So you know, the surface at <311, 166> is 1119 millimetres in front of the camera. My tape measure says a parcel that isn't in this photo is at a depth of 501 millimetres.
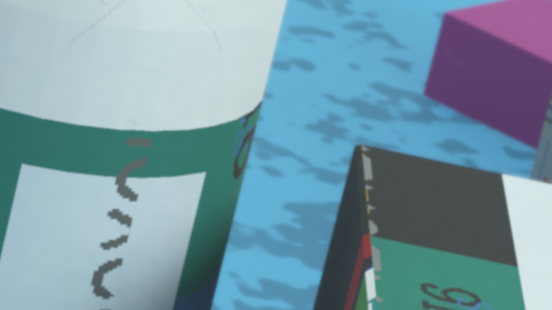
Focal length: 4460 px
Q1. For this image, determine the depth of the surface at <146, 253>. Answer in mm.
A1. 797

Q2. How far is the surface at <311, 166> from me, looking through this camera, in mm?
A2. 1119

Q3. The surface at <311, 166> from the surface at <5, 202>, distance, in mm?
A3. 339

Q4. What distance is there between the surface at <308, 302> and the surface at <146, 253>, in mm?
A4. 240

